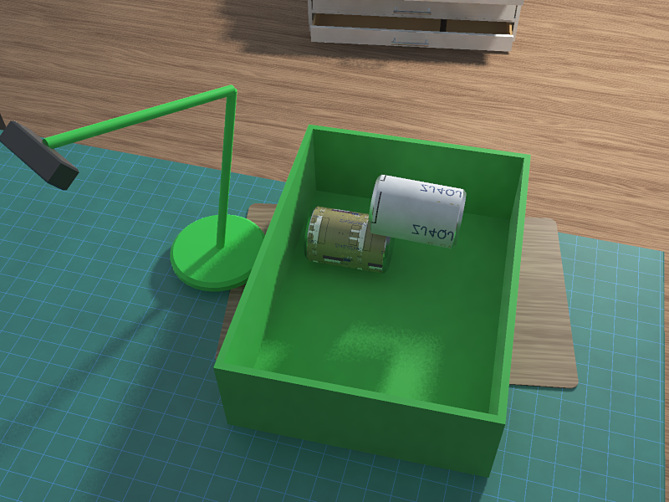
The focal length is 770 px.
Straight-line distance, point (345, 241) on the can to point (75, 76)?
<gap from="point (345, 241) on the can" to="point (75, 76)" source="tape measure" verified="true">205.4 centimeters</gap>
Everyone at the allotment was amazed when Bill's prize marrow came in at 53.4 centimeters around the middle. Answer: I get 205.4 centimeters.
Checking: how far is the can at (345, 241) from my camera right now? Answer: The depth is 94.2 centimeters.
